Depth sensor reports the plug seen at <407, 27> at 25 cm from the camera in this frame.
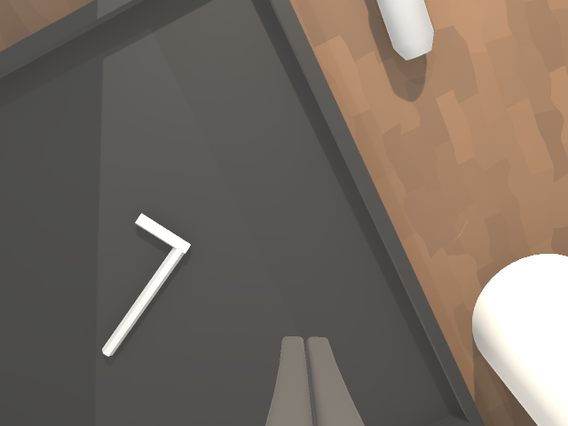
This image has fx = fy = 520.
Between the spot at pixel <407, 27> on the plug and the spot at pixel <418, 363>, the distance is 19.8 cm.
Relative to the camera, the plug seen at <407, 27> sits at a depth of 25 cm.
